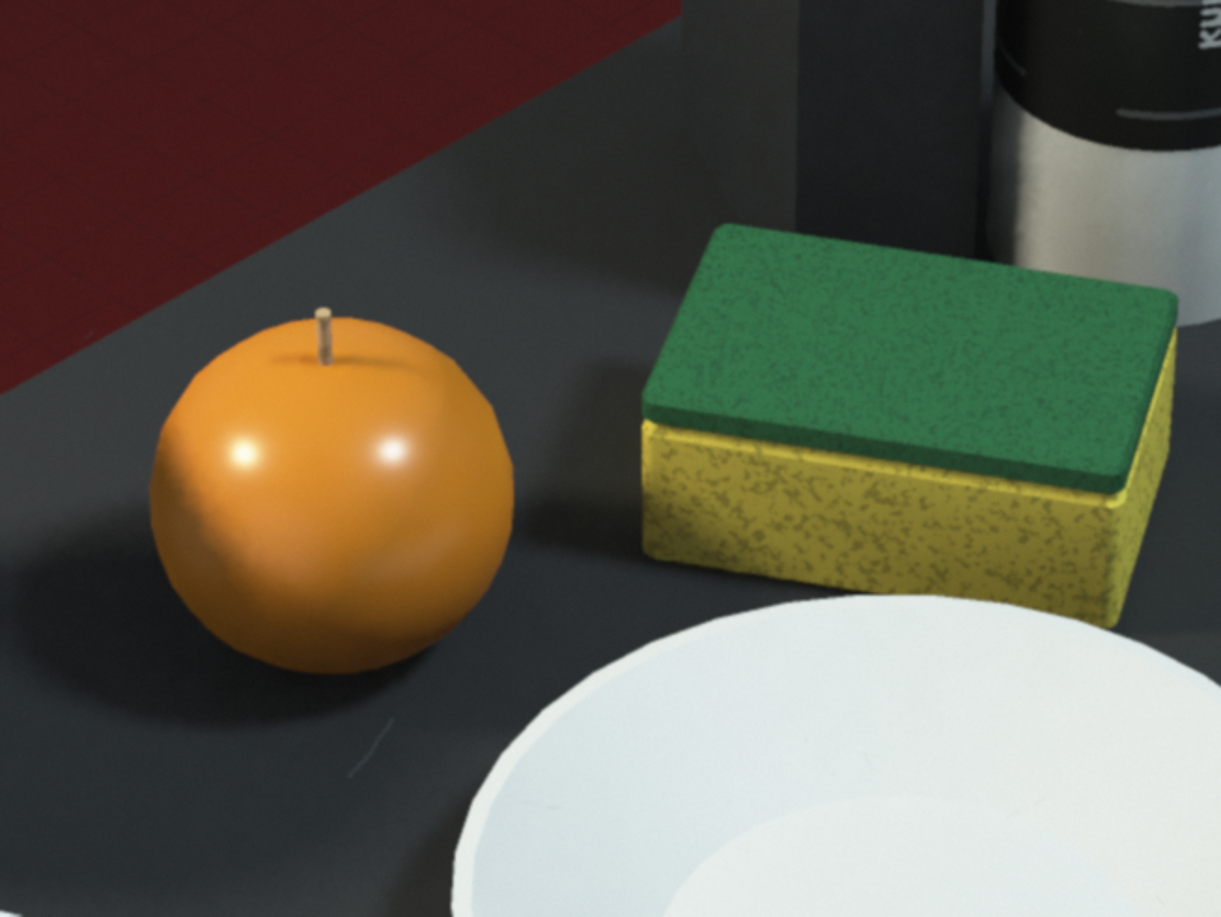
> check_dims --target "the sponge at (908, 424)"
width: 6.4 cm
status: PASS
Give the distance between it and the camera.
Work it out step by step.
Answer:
Physical size = 6.4 cm (as stated)
Edge pixels: (879, 592), (931, 254)
Size in the image = sqrt((931 - 879)**2 + (592 - 254)**2) = 342 px
Focal length ~ 5210 px
Depth = focal length * physical size / size in the image = 5210 * 6.4 / 342 = 97.5 cm
